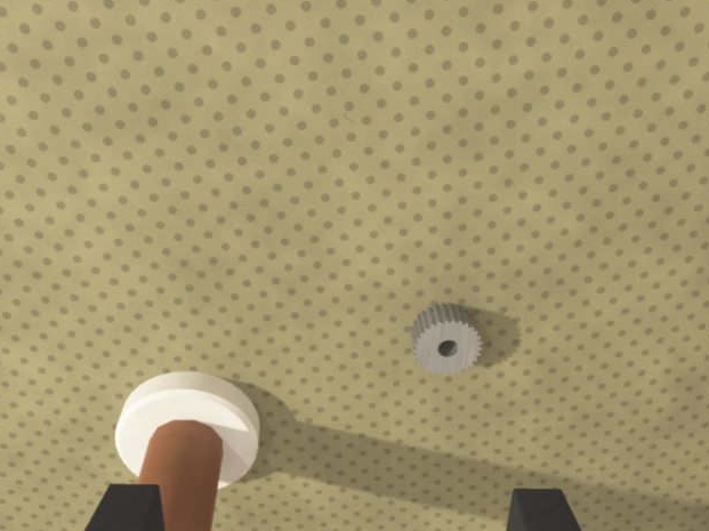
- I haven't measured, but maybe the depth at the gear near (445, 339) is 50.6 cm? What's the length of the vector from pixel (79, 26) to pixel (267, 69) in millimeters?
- 92 millimeters
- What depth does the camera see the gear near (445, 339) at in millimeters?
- 428 millimeters
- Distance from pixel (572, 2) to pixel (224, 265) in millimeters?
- 232 millimeters
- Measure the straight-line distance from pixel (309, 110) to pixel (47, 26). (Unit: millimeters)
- 132 millimeters
